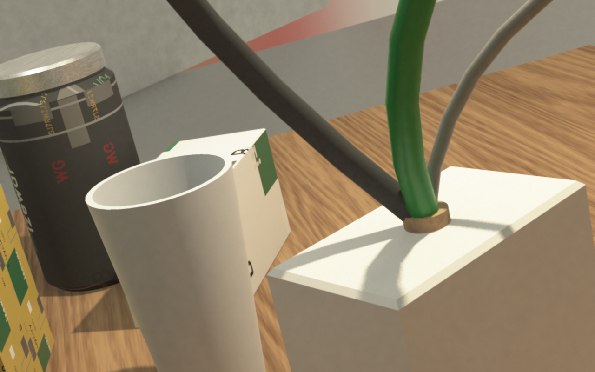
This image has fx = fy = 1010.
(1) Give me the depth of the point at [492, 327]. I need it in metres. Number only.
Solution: 0.312
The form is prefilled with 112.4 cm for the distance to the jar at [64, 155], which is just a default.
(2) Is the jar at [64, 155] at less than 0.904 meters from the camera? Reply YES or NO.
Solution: YES
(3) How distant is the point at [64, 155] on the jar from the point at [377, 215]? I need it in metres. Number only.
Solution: 0.301
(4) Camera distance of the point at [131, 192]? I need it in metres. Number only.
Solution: 0.469
